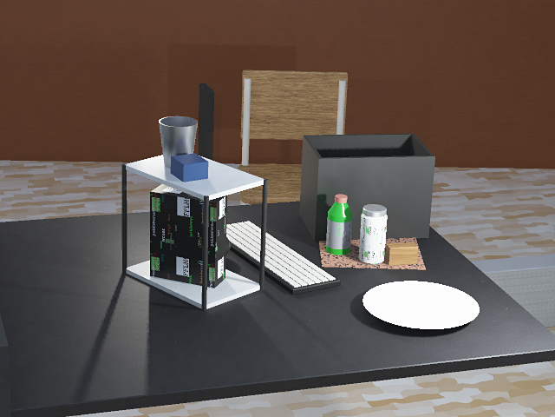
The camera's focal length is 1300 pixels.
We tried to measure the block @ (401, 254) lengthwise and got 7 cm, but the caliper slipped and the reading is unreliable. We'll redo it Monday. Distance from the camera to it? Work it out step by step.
True size: about 7.8 cm
Endpoints: (385, 254), (417, 253)
Size in pixels = sqrt((417 - 385)^2 + (254 - 253)^2) = 32 px
Distance = focal length * true size / size in pixels = 1300 * 7.8 / 32 = 316.9 cm
